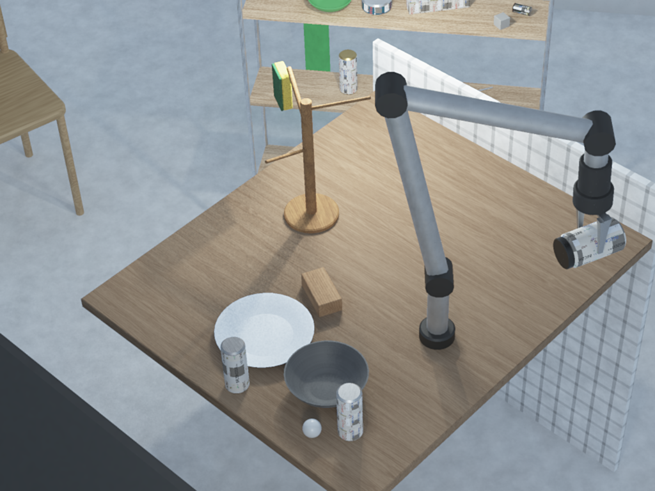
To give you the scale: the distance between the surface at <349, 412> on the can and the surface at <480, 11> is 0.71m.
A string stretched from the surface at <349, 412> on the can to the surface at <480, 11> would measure 0.71m.
